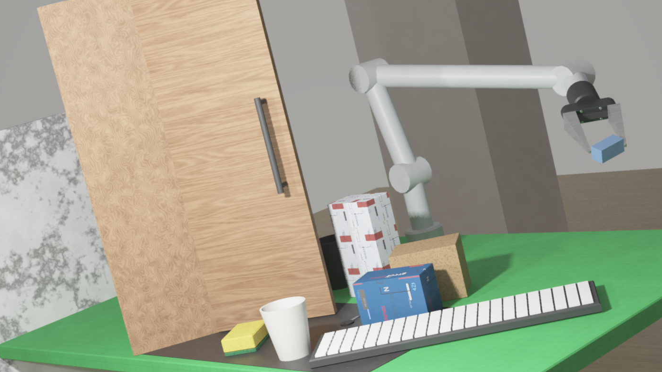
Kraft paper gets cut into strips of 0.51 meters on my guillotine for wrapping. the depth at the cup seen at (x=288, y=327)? 1.92 meters
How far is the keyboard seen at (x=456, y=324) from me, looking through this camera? 1.85 meters
